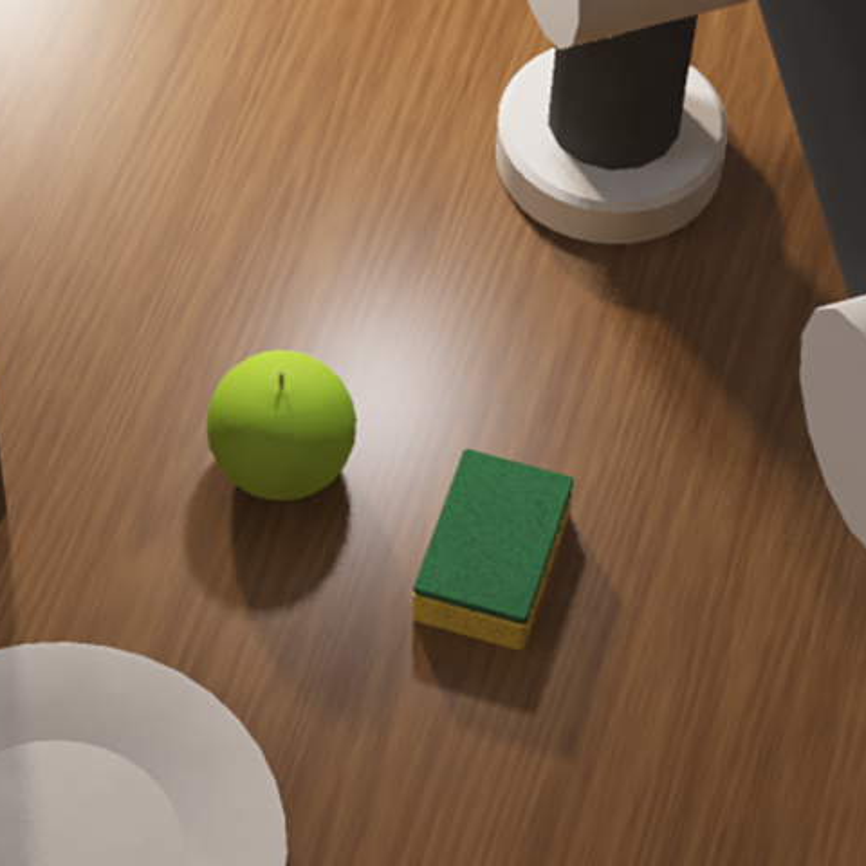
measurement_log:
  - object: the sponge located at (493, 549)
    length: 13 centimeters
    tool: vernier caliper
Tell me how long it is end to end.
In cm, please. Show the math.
Real span: about 13.0 cm (from the question)
Answer: 13.0 cm
